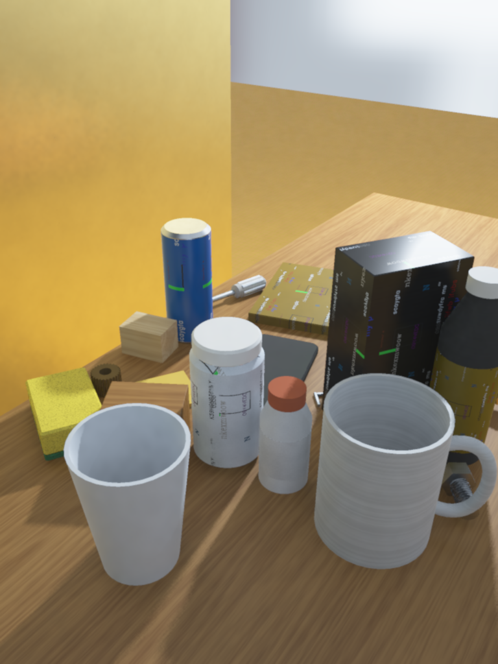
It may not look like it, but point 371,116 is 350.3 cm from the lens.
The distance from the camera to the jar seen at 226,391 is 37.7 cm.
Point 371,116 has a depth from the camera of 350.3 cm.
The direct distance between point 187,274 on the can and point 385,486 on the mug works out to 25.7 cm.
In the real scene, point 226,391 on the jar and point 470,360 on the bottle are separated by 14.7 cm, point to point.
